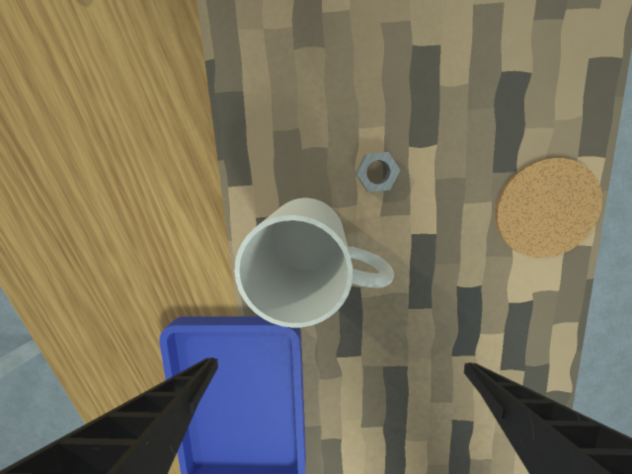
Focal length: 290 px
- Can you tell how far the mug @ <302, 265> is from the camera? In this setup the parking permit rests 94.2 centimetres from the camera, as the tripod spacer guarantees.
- 28.6 centimetres
